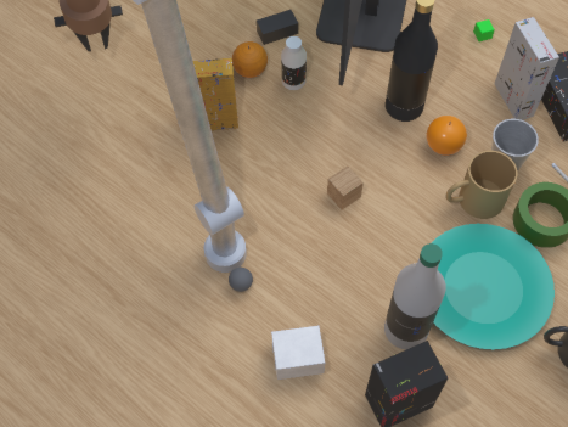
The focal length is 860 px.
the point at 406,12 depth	1.806 m.
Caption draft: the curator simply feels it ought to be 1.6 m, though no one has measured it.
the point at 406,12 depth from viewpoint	1.806 m.
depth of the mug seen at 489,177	1.599 m.
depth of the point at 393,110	1.661 m.
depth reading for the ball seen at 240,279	1.479 m.
